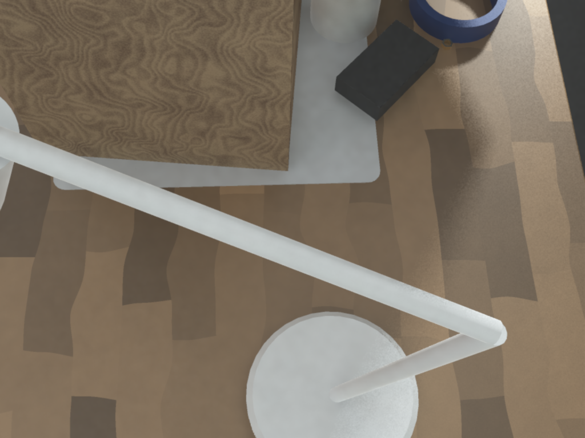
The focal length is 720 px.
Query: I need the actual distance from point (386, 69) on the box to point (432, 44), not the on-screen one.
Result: 5.4 centimeters
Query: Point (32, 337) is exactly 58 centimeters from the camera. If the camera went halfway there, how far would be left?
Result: 29 centimeters
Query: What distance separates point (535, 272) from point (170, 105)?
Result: 33.5 centimeters
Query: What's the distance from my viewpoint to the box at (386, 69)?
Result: 66.8 centimeters
